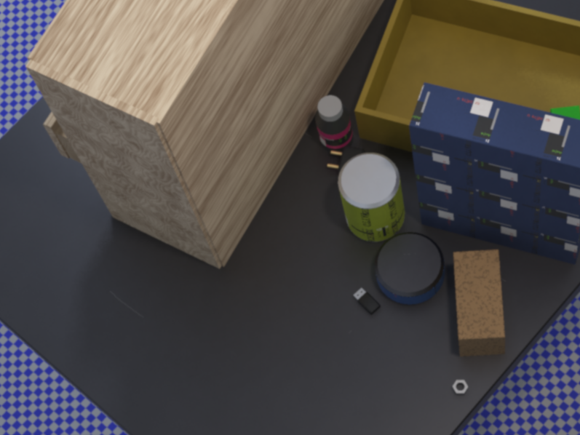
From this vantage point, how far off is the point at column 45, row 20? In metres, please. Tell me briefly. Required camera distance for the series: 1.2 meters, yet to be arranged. The camera is separated from the point at column 45, row 20 by 3 meters.
